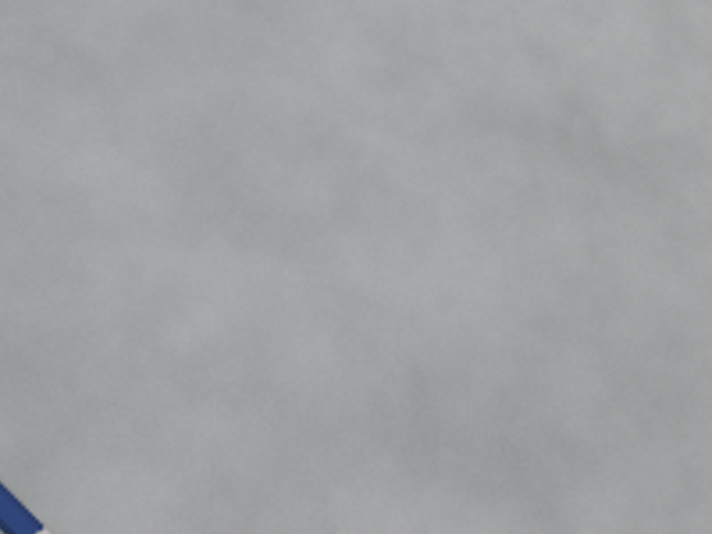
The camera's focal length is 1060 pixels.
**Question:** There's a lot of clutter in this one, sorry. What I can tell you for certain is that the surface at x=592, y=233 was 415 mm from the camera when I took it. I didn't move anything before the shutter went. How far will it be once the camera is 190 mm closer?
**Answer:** 225 mm.

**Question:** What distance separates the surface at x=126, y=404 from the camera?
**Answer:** Roughly 344 mm.

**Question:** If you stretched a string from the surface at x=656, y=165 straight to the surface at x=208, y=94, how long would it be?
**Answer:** Roughly 188 mm.

